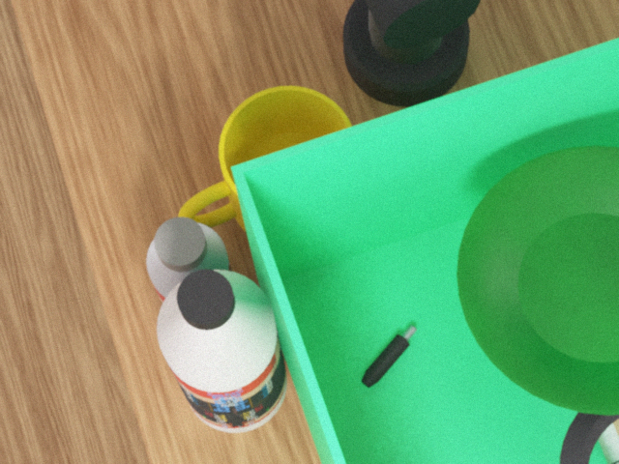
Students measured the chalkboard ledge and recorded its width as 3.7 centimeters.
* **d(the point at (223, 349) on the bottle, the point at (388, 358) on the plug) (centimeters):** 18.2
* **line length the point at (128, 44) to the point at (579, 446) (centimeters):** 43.8
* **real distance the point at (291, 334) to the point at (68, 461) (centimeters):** 91.6
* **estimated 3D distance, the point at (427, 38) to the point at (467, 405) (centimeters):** 23.5
